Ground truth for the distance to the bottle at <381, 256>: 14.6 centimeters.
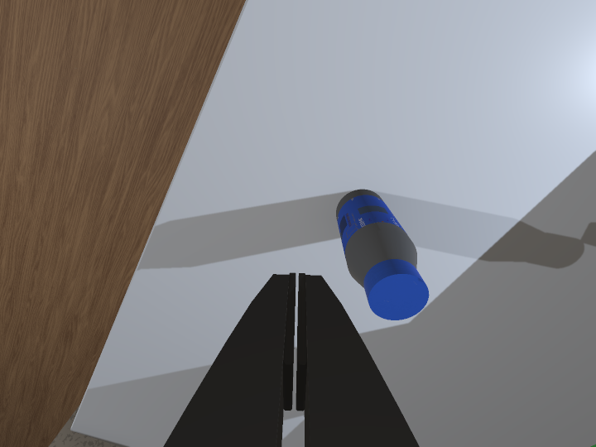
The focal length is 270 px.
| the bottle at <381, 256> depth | 14.6 centimeters |
